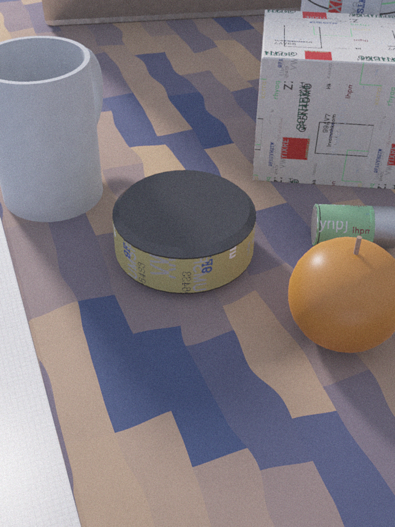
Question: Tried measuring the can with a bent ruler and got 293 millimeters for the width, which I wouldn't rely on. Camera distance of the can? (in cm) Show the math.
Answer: Real size ≈ 8.1 cm
Opposite edges: (113, 232), (254, 232)
Size in the image = 254 − 113 = 141 px
Focal length ≈ 670 px
Distance from the camera = focal length × real size / size in the image = 670 × 8.1 / 141 = 38.5 cm
